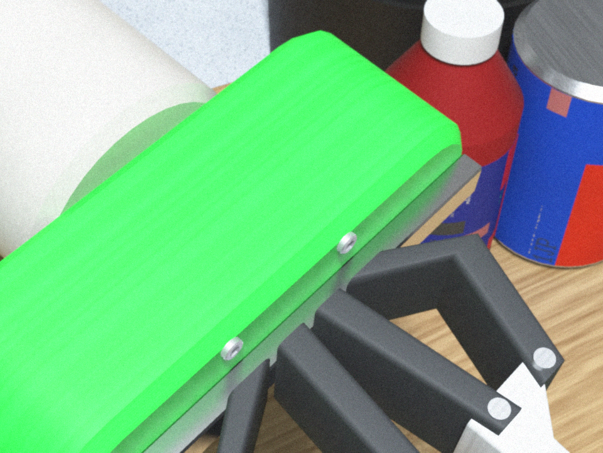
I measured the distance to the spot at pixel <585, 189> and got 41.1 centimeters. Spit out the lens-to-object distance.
41.1 centimeters

